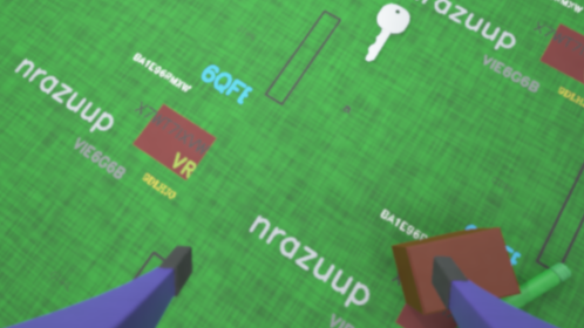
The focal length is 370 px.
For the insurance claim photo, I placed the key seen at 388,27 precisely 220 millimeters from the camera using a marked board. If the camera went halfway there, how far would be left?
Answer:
110 millimeters.
